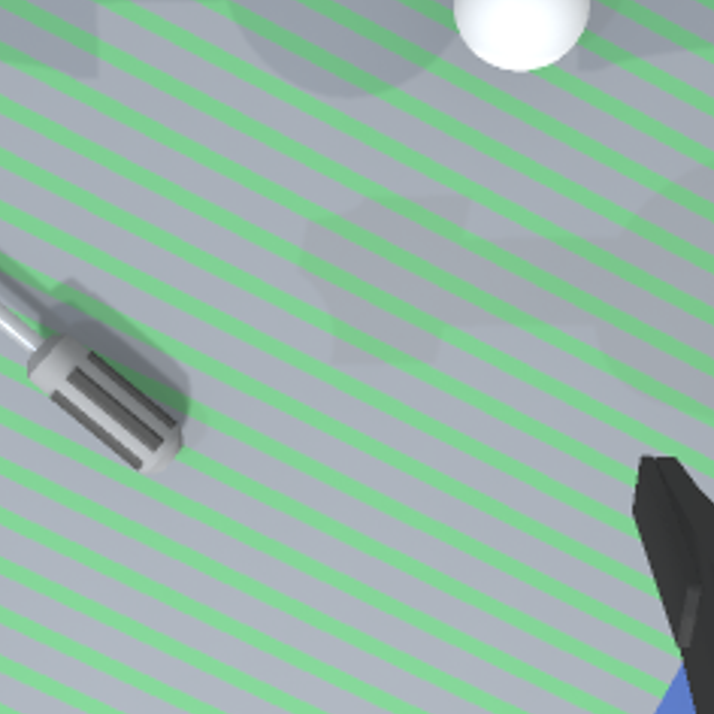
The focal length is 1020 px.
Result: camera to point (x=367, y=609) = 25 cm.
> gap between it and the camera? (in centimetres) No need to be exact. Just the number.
25
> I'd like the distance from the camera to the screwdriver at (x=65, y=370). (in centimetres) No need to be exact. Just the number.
22
